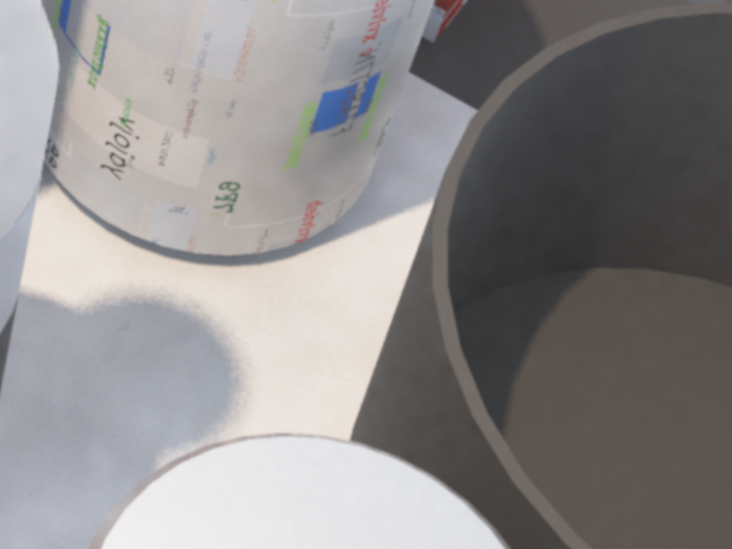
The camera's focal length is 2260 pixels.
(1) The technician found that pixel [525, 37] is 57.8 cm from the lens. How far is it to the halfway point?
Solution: 28.9 cm
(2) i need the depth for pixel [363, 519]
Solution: 31.9 cm
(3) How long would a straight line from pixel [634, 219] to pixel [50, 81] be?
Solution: 19.7 cm
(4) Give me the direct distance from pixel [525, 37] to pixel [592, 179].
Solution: 8.7 cm
